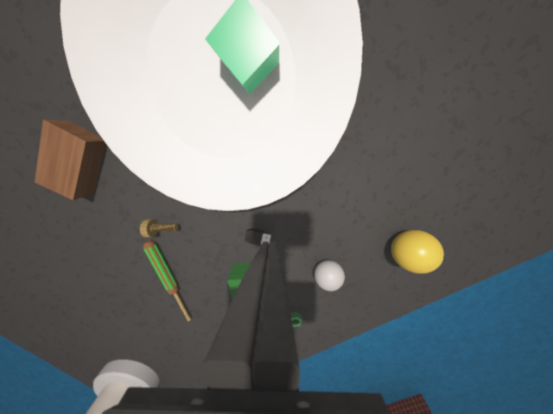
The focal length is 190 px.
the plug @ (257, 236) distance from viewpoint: 20.8 cm.
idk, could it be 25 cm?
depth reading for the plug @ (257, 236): 20.8 cm.
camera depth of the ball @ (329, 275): 19.9 cm.
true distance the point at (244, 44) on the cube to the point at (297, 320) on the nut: 29.4 cm.
